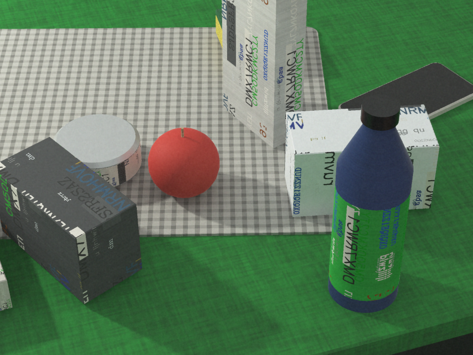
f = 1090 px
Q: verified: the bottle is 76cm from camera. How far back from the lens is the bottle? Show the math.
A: Distance from the camera = 76.0 cm, as given
No estimate is needed, so the answer is 76.0 cm.
